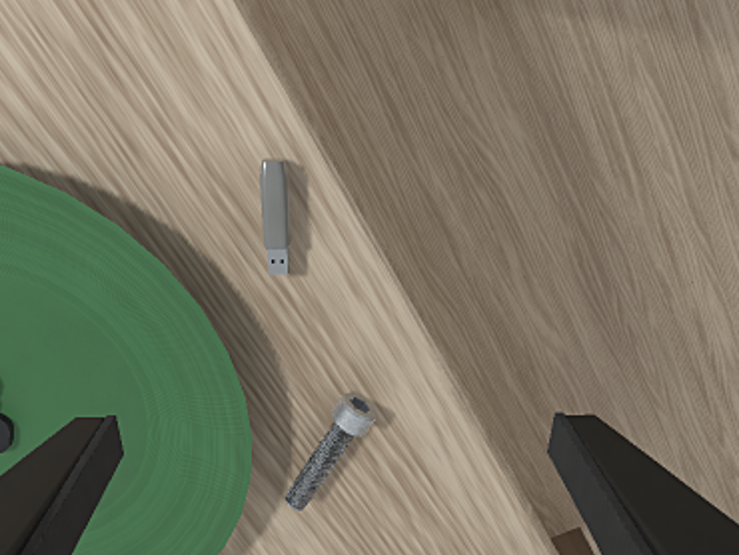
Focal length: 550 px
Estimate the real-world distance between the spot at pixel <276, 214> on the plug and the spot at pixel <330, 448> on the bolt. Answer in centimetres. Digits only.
11.1
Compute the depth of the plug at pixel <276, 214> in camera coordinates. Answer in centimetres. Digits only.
21.4
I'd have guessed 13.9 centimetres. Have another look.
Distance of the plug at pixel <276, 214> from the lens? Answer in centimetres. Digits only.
21.4
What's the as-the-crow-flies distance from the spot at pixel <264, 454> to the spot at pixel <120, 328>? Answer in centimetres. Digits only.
9.3
